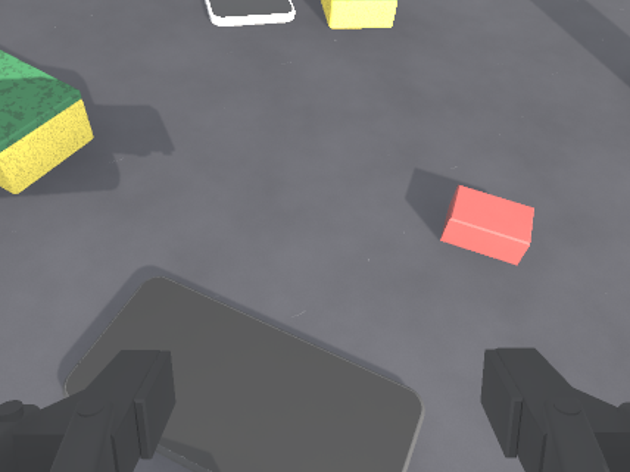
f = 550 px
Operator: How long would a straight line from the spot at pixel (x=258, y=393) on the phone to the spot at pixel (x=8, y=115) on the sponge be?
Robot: About 8.2 inches
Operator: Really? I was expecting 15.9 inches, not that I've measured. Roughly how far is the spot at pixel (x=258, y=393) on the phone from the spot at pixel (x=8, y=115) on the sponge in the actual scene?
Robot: About 8.2 inches
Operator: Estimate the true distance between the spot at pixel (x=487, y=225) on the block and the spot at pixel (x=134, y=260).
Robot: About 7.8 inches
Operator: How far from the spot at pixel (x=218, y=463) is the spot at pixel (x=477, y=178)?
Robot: About 9.4 inches
